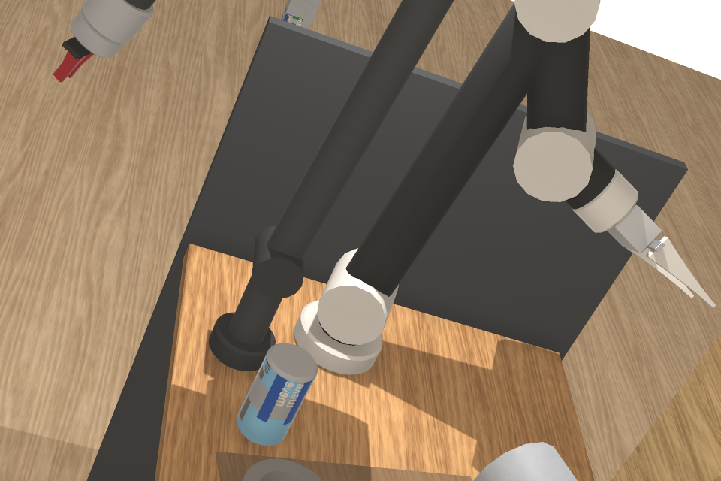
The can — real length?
13 centimetres
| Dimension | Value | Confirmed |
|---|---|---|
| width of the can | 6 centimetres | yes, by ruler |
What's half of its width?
3 centimetres
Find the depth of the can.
133 centimetres
